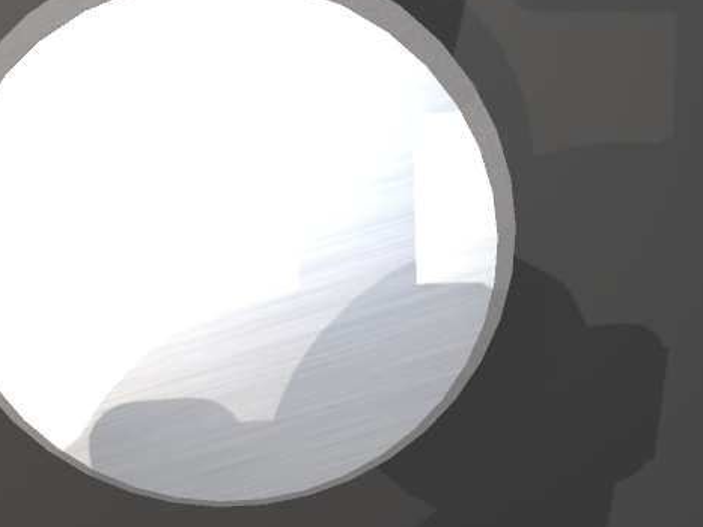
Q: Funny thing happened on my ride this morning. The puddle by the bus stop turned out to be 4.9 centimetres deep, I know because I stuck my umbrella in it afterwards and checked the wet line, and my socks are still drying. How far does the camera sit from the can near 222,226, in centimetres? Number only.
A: 10.1
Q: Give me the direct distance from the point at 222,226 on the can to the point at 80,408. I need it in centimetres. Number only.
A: 3.5
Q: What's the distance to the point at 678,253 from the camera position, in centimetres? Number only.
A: 15.1
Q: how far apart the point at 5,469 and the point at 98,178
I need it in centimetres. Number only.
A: 8.2
